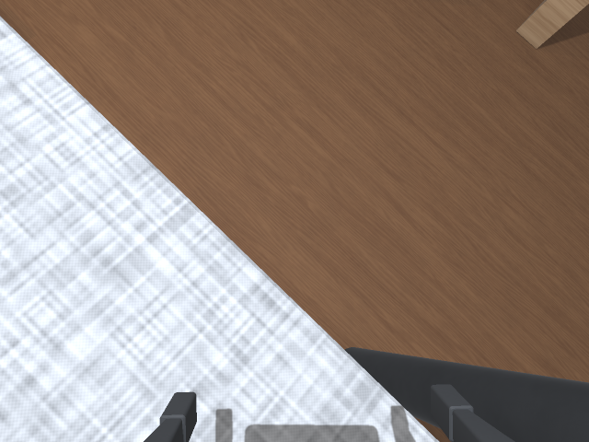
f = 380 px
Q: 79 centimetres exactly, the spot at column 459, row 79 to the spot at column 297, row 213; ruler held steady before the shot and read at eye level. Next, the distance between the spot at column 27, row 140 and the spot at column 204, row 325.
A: 15.5 centimetres
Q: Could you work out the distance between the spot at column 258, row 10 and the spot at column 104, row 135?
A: 119.9 centimetres
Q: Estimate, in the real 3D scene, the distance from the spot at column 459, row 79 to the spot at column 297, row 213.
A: 79 centimetres
